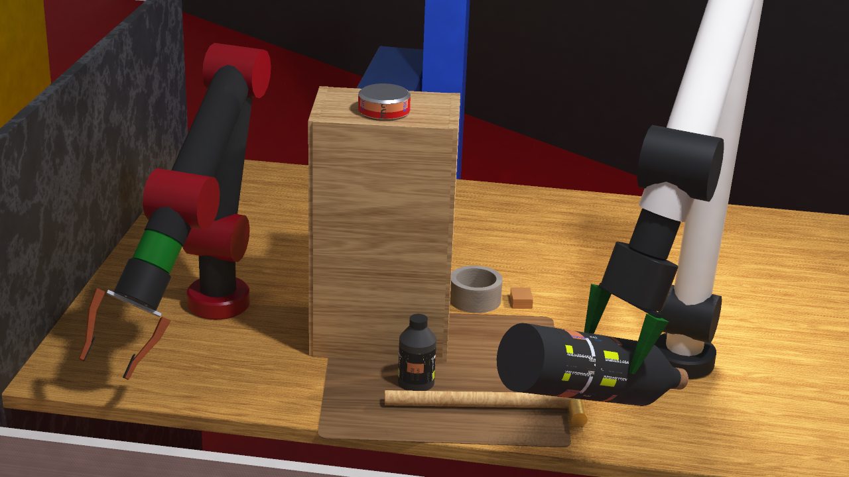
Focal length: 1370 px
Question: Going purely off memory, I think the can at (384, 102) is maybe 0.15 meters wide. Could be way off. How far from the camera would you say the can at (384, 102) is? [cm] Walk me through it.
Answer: True size: about 8.3 cm
Opposite edges: (358, 102), (410, 102)
Size in the image = 410 - 358 = 52 px
Depth = focal length * true size / size in the image = 1370 * 8.3 / 52 = 218.7 cm
